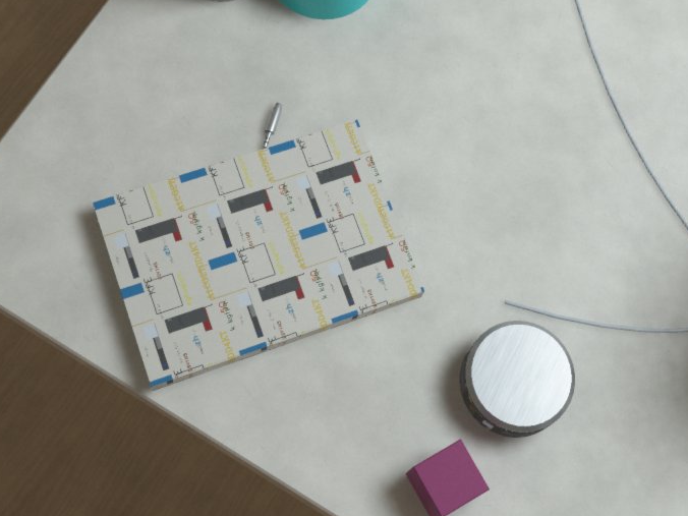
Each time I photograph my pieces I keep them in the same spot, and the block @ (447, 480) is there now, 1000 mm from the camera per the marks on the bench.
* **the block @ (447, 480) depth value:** 1000 mm
